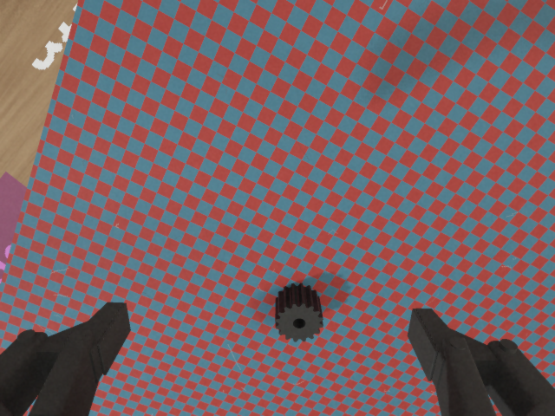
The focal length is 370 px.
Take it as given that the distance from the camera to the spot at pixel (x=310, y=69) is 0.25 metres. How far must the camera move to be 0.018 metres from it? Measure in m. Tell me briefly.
Going by the figure you gave, it's 0.232 metres.

